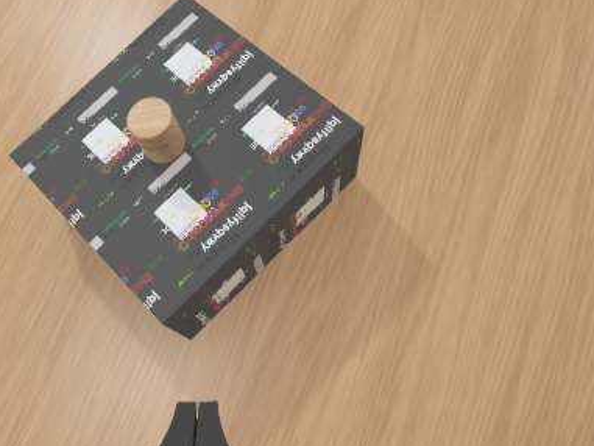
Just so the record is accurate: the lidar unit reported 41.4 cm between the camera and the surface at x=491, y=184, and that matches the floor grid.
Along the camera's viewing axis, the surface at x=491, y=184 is 41.4 cm out.
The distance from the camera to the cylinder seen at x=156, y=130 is 31.4 cm.
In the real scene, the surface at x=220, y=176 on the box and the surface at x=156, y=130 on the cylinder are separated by 5.2 cm, point to point.
